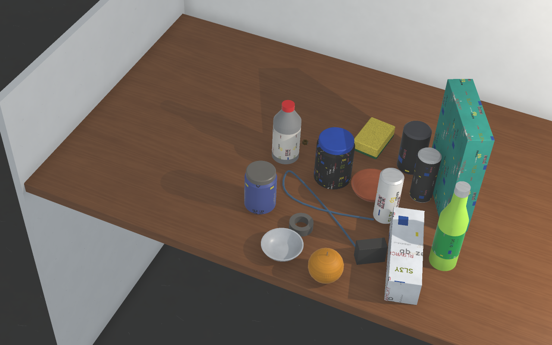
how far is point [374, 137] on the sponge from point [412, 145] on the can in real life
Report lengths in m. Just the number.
0.14
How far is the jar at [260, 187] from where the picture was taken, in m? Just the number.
1.82
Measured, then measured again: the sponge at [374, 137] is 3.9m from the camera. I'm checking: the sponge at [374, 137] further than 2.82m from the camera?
Yes
